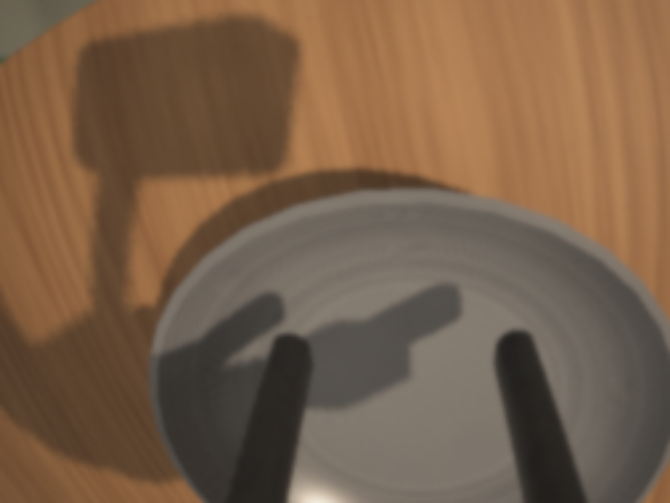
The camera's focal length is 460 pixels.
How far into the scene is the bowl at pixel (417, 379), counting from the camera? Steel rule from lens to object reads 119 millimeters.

119 millimeters

